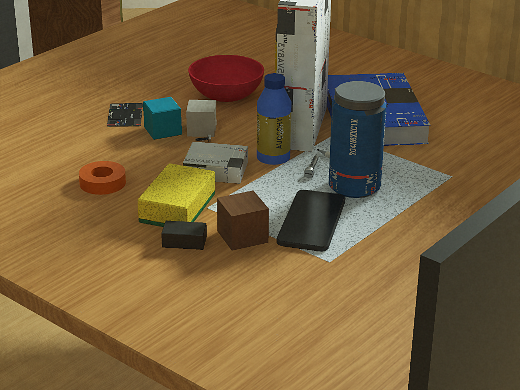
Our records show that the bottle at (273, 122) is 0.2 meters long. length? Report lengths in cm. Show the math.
Actual span ≈ 20.0 cm (given)
So the length is 20.0 cm.
